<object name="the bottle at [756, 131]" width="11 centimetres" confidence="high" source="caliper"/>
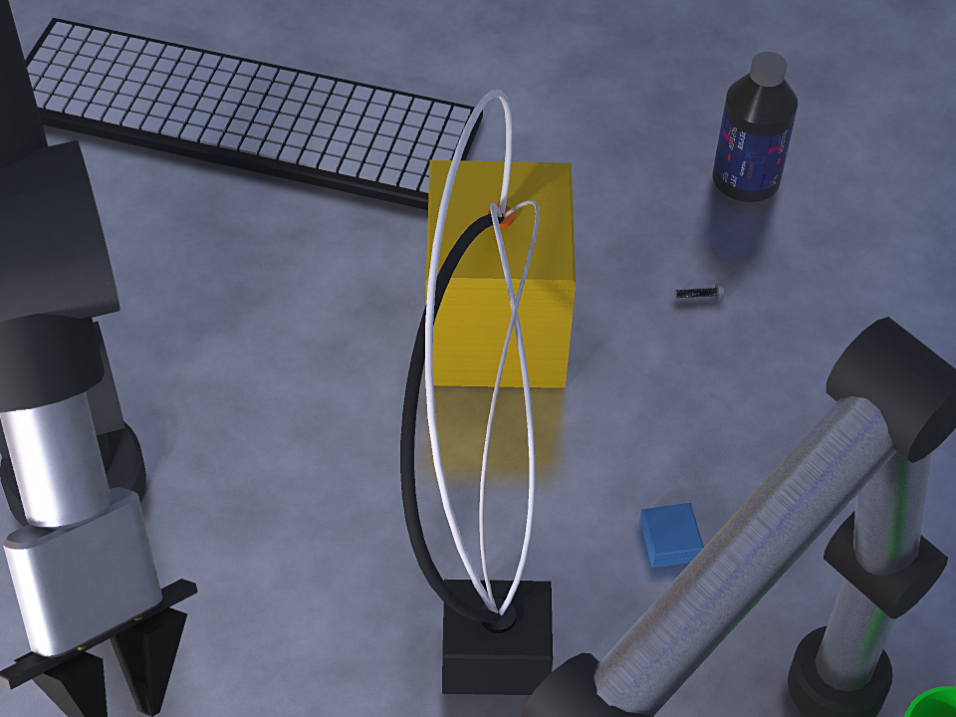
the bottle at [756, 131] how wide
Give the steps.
Physical size = 11.0 cm (your figure)
No estimate is needed, so the answer is 11.0 cm.
